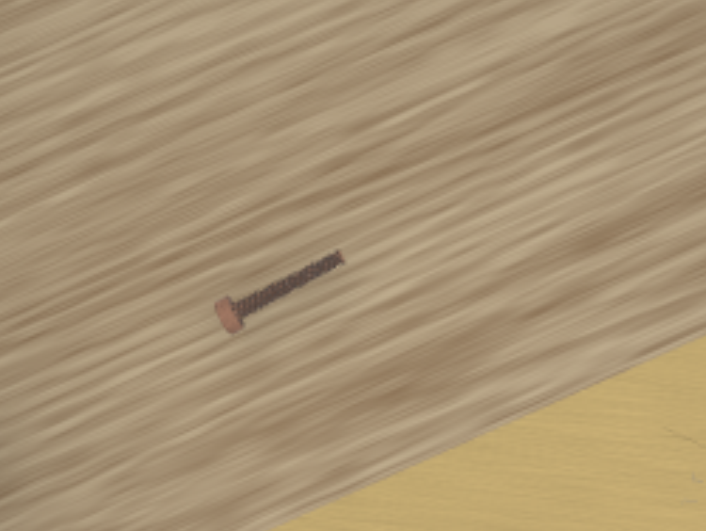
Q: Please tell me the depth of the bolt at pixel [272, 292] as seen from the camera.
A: About 15.8 centimetres.
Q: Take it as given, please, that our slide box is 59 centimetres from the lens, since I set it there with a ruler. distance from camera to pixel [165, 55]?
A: About 17.7 centimetres.
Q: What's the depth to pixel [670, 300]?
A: About 15.6 centimetres.
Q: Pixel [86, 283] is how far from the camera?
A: About 16.7 centimetres.
